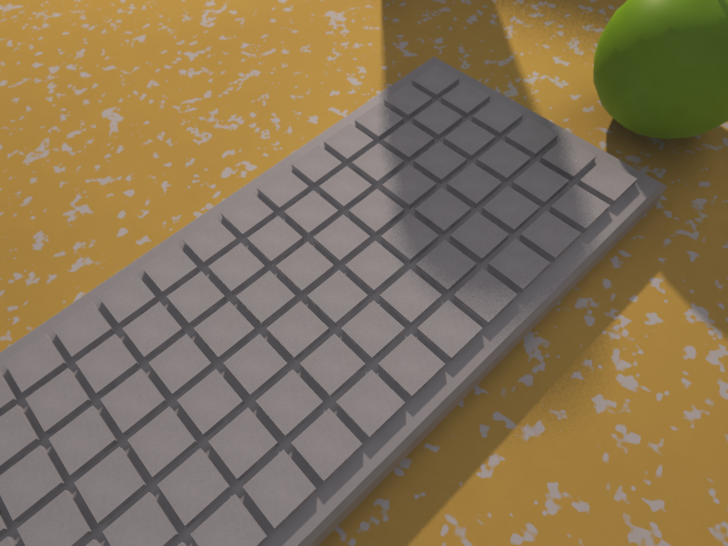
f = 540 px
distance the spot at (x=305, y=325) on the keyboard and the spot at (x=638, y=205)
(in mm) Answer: 139 mm
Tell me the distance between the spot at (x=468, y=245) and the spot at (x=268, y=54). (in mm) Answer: 181 mm
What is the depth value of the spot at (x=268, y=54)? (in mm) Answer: 308 mm
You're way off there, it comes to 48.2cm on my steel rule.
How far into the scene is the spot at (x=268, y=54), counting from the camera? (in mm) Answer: 482 mm
